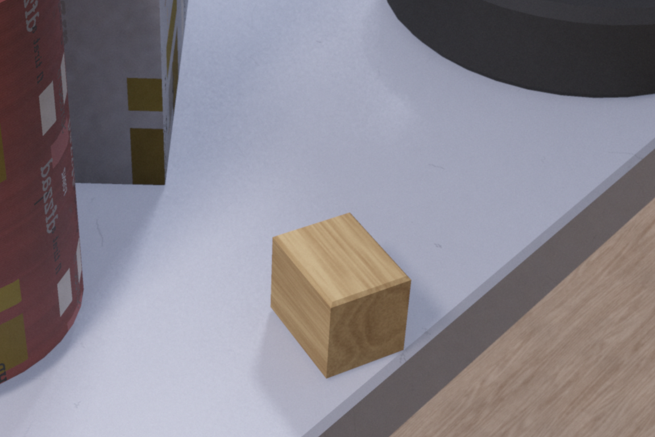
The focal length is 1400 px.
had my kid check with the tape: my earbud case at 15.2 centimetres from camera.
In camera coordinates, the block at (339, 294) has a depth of 35.2 centimetres.
